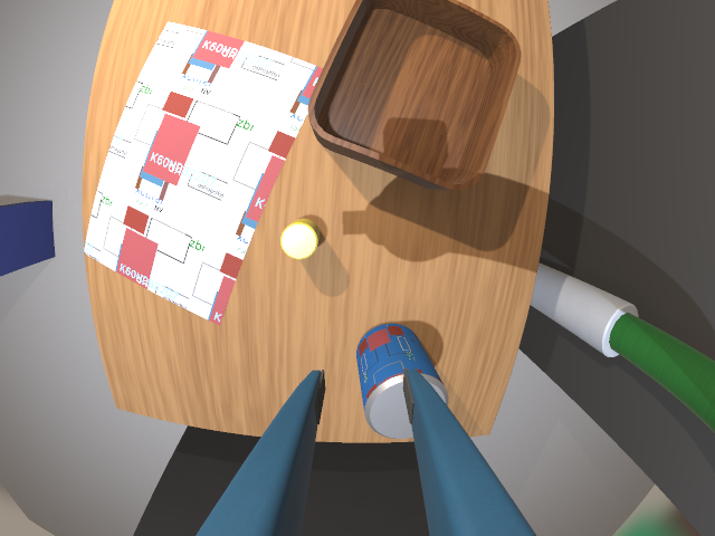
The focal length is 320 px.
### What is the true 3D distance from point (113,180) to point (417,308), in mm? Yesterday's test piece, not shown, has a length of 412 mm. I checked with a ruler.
Roughly 380 mm

